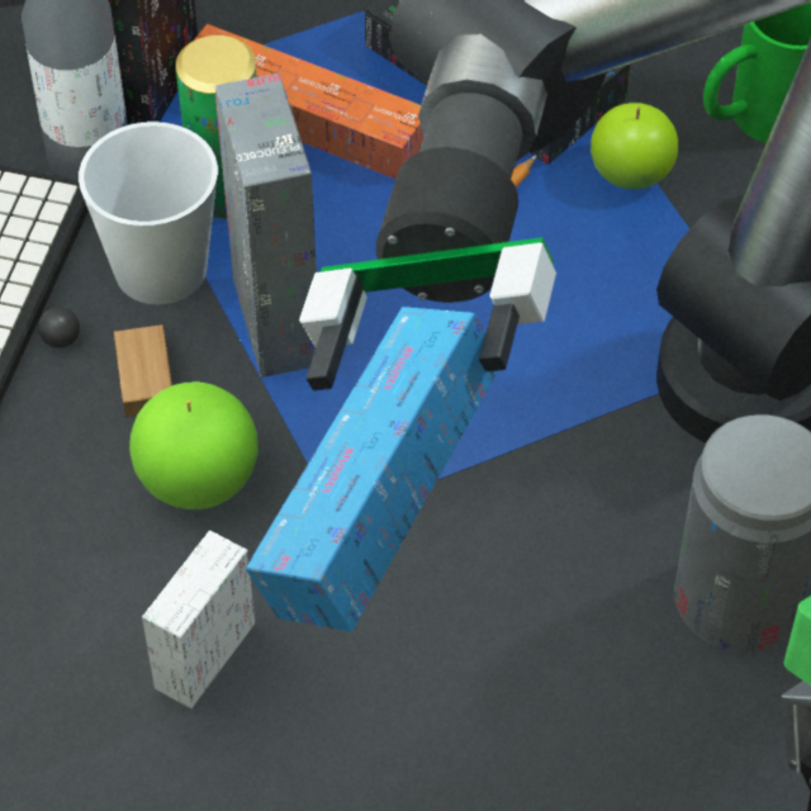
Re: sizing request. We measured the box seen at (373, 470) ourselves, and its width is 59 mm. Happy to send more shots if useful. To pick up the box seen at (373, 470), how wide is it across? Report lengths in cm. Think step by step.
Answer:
Real size ≈ 5.9 cm (given)
There's nothing to calculate: the width is 5.9 cm.
